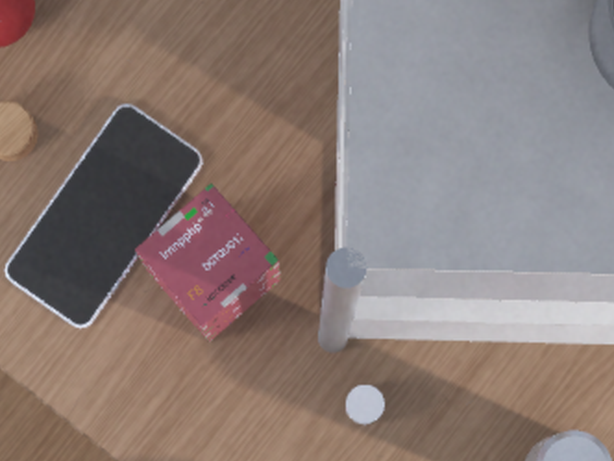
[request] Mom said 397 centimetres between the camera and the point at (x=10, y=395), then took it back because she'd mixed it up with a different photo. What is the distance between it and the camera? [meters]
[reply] 3.15 metres.
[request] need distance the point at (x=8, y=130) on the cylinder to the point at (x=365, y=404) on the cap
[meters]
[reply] 0.33 metres.
